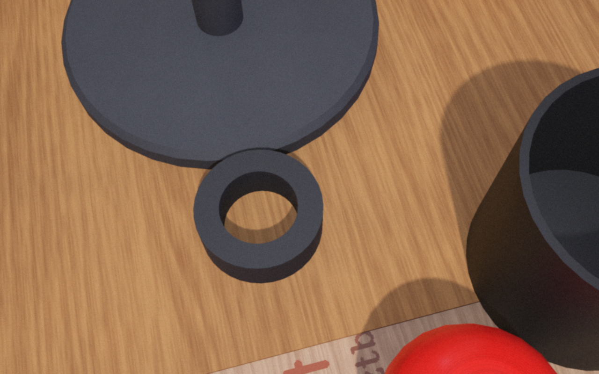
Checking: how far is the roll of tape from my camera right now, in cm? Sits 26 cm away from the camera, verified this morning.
26 cm

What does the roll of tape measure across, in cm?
roughly 4.9 cm

